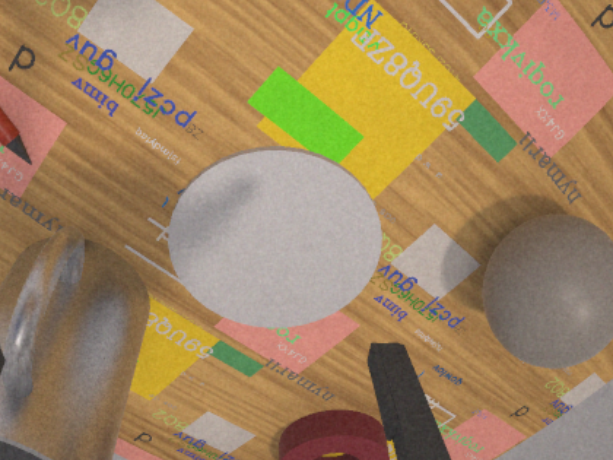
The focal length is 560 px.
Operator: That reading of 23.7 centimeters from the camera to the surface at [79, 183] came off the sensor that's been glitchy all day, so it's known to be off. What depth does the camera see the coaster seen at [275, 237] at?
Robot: around 24.1 centimeters
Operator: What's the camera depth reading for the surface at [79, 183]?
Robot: around 22.6 centimeters
